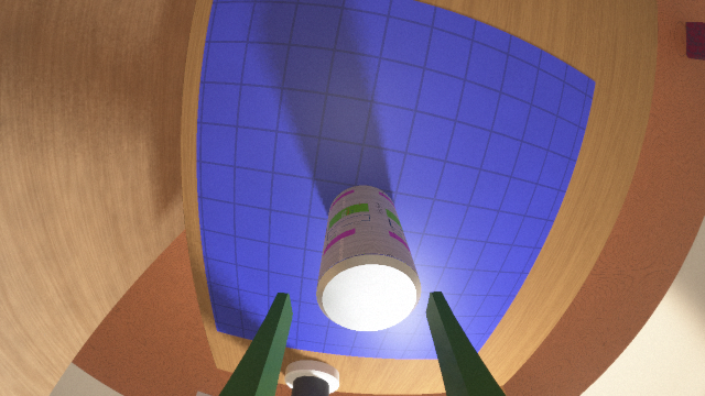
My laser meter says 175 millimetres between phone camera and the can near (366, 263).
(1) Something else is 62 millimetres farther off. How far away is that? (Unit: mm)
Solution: It works out to 237 millimetres.
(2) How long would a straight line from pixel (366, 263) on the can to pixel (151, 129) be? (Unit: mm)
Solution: It comes to 791 millimetres.
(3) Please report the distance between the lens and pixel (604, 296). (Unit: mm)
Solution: That's 1811 millimetres.
